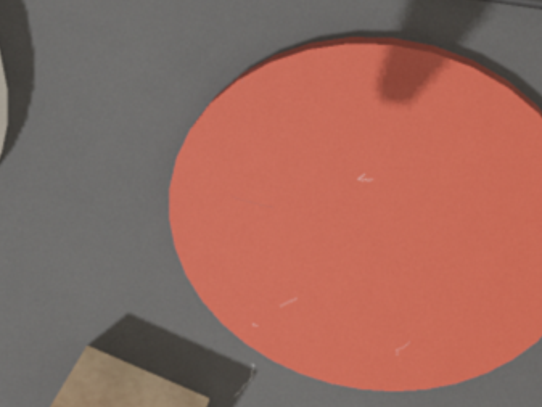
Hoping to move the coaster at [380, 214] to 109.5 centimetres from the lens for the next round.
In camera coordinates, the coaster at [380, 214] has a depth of 18.6 centimetres.
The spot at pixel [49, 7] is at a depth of 18 centimetres.
